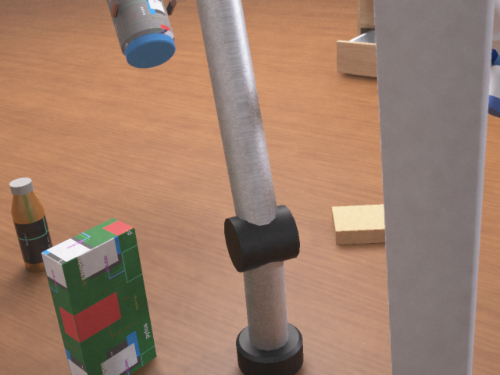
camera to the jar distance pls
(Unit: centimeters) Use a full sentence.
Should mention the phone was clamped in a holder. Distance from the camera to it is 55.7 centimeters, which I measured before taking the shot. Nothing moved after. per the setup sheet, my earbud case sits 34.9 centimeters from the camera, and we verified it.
The jar has a depth from the camera of 55.7 centimeters.
